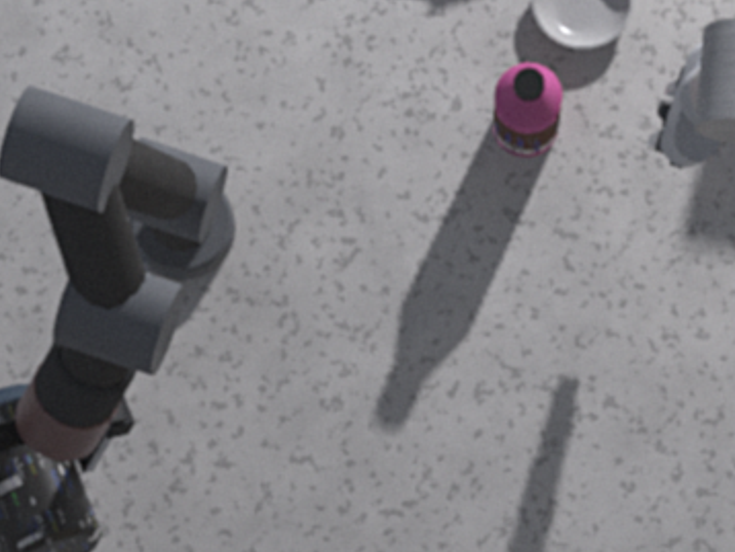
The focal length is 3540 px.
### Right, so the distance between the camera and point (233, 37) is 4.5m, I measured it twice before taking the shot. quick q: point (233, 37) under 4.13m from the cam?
No.

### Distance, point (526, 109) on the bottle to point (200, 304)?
The distance from point (526, 109) on the bottle to point (200, 304) is 0.48m.

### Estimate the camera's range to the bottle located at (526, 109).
The bottle located at (526, 109) has a depth from the camera of 4.3m.

